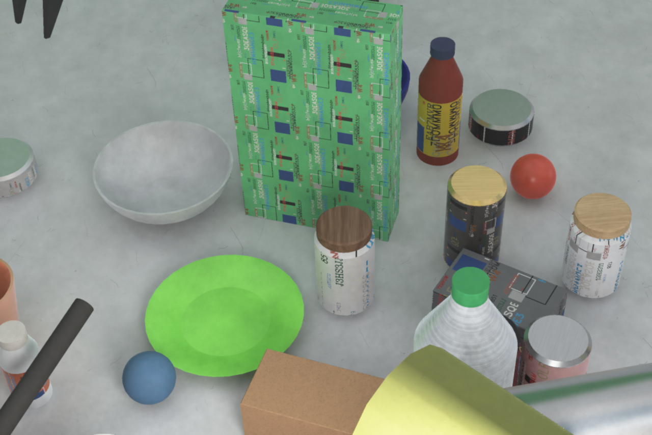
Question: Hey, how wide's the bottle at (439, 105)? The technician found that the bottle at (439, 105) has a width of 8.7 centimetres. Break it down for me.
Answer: Real span = 8.7 cm (given)
There's nothing to calculate: the width is 8.7 cm.
